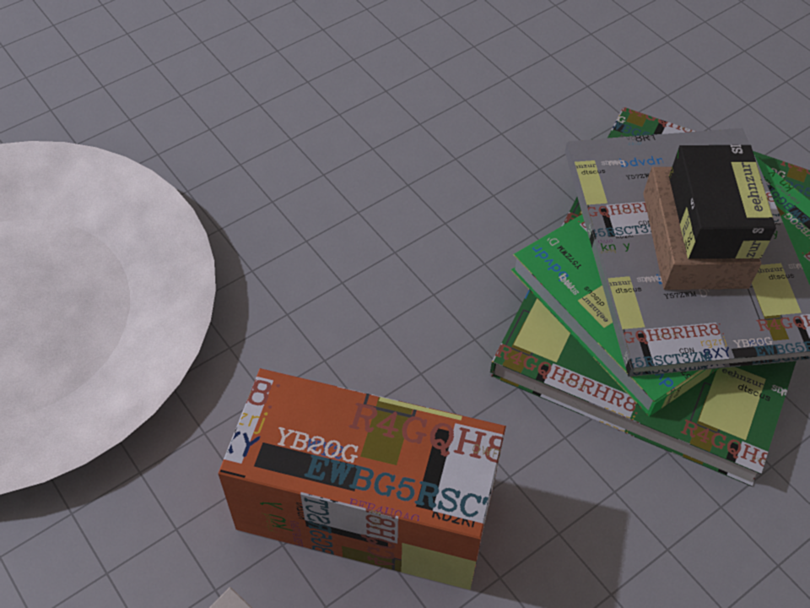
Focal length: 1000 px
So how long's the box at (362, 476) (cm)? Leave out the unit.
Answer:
13
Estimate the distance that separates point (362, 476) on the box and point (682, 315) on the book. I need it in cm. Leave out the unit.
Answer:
21.6
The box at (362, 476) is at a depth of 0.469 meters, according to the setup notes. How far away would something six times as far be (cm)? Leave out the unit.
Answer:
281.4
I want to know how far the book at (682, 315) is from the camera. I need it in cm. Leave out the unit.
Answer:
55.7
